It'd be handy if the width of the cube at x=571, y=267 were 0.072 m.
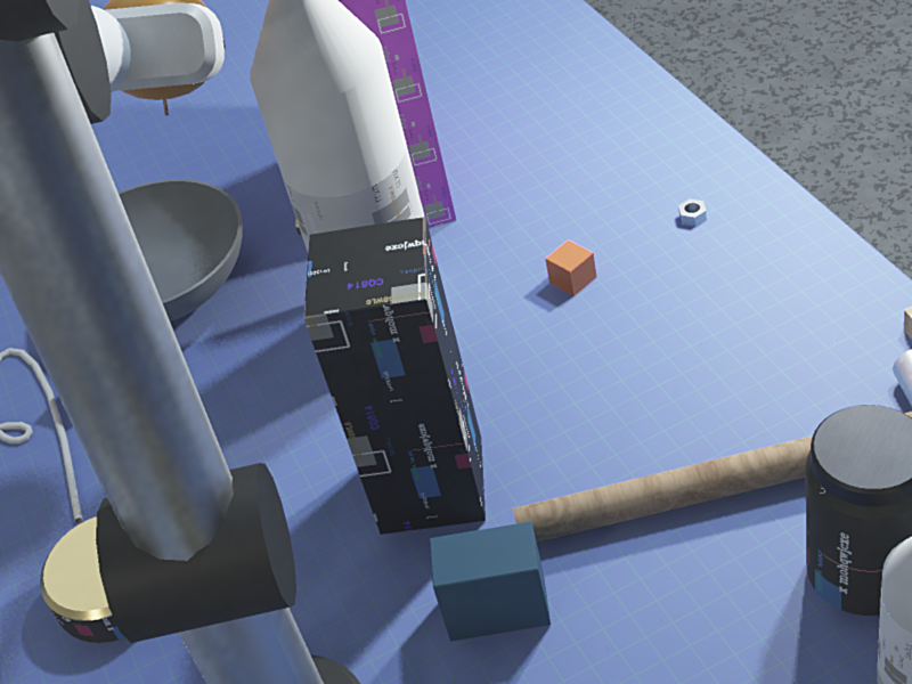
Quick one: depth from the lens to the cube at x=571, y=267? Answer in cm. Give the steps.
True size ≈ 3.8 cm
Edge pixels: (552, 283), (590, 251)
Size in the image = √((590 − 552)² + (283 − 251)²) = 50 px
Focal length ≈ 1420 px
Distance = focal length × true size ÷ size in the image = 1420 × 3.8 ÷ 50 = 107.9 cm
